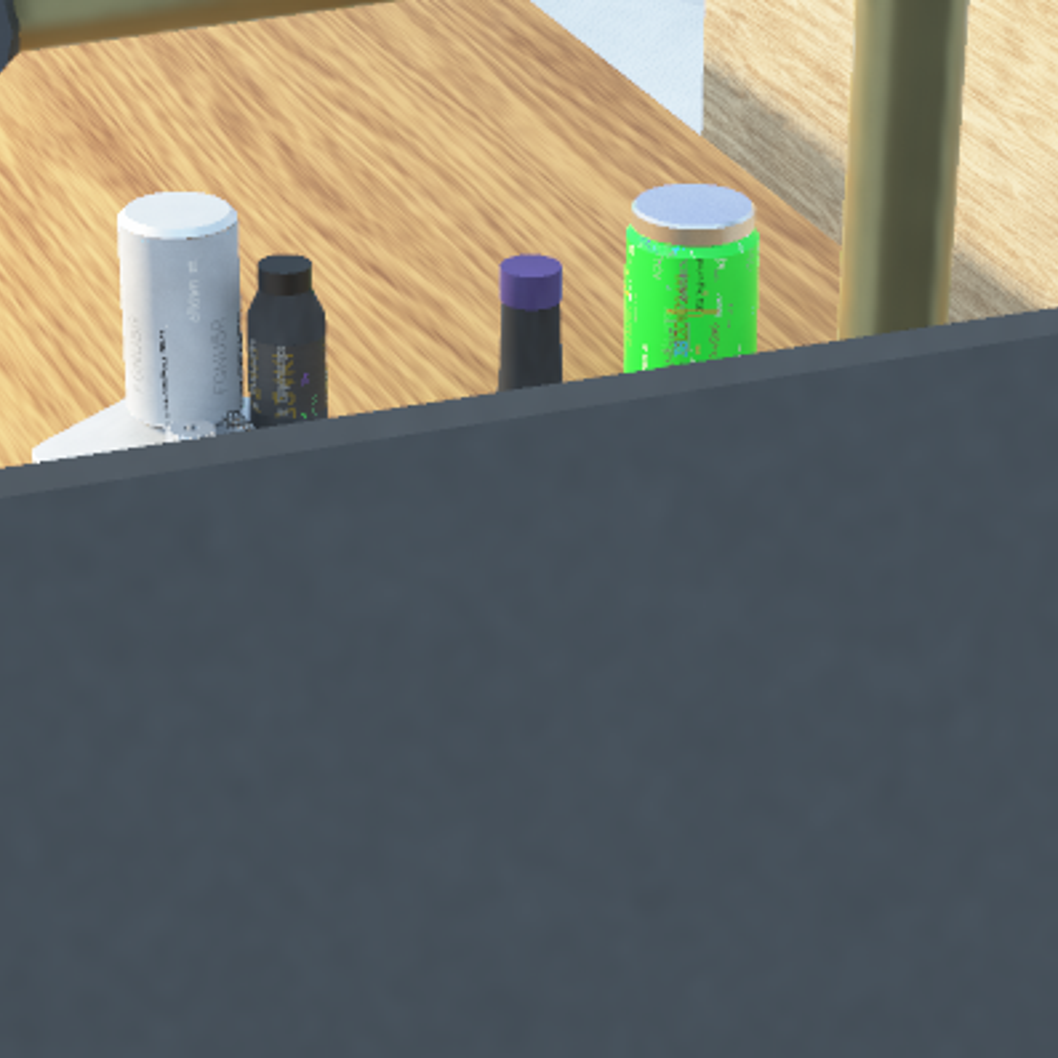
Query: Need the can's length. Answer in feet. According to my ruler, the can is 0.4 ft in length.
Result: 0.4
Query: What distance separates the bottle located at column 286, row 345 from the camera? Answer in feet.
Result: 6.8
